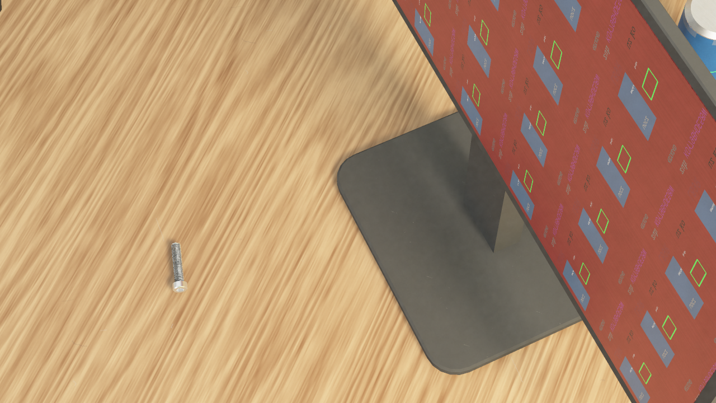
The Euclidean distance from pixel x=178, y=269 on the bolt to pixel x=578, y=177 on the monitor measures 40.7 cm.
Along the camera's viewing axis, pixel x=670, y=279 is 74.3 cm out.
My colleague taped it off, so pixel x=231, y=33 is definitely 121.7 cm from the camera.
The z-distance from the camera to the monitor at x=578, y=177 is 81.6 cm.
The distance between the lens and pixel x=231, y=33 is 121.7 cm.
